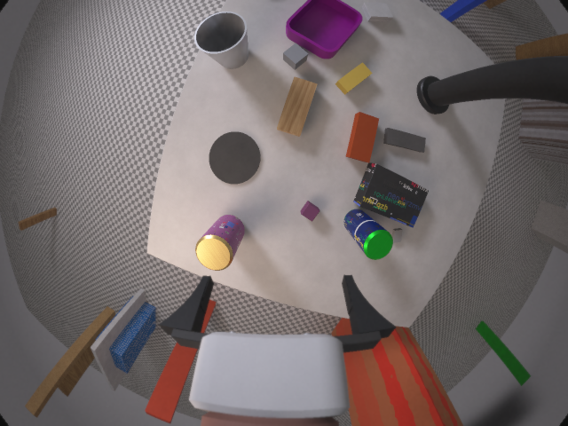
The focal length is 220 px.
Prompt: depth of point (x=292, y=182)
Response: In camera coordinates, point (x=292, y=182) has a depth of 425 millimeters.

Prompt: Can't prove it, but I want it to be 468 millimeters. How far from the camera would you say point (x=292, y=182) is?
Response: Point (x=292, y=182) sits 425 millimeters from the camera.

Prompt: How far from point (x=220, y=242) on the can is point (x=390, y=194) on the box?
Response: Measured in 3D, the distance from point (x=390, y=194) on the box to point (x=220, y=242) on the can is 325 millimeters.

